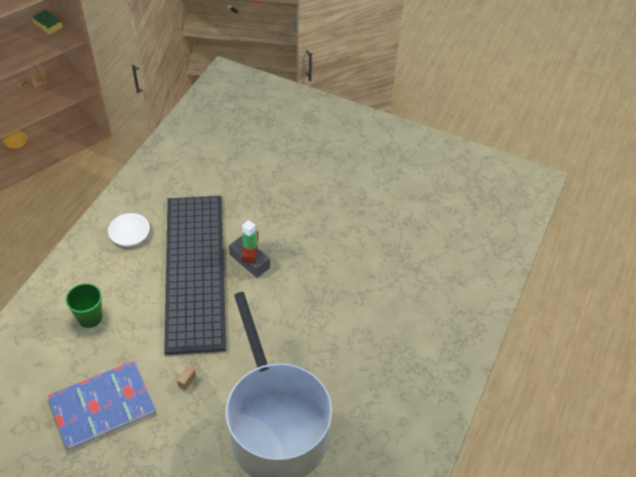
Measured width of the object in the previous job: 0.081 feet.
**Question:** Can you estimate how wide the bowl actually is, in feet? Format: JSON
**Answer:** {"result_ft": 0.3}

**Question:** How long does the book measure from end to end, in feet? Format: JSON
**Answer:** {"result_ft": 0.6}

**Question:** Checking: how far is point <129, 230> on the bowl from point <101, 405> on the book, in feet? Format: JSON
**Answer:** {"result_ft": 1.5}

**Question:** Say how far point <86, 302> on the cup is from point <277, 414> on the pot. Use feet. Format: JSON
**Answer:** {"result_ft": 1.6}

